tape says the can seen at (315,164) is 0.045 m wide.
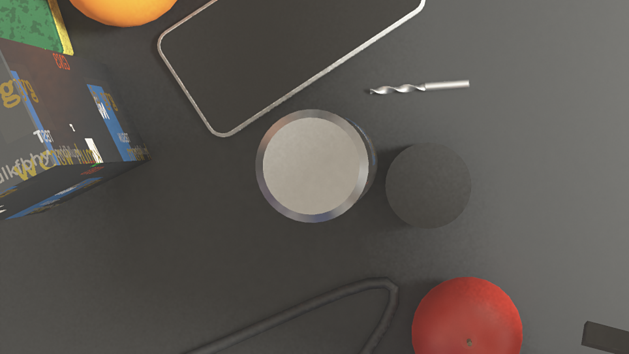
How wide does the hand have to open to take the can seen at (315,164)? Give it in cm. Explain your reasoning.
Actual size = 4.5 cm (given)
So the width is 4.5 cm.
